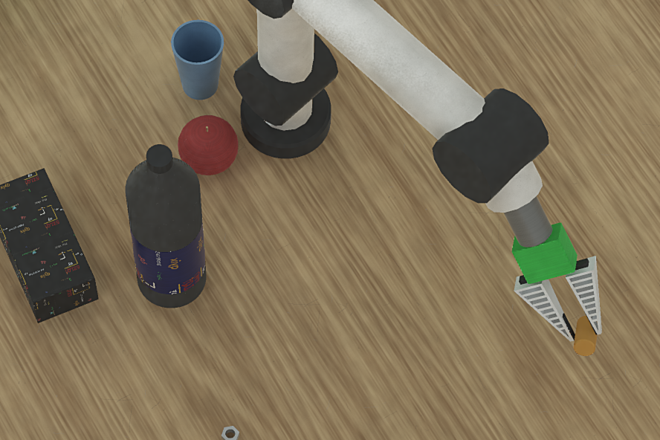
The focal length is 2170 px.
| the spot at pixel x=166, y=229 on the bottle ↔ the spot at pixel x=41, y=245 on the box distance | 0.8 ft |
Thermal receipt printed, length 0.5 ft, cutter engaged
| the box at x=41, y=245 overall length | 0.6 ft |
